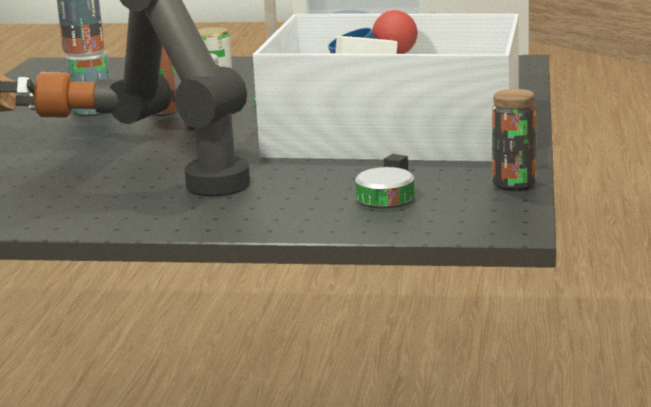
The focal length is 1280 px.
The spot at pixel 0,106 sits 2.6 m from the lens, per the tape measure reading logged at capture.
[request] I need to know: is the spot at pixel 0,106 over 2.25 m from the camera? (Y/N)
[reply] Y
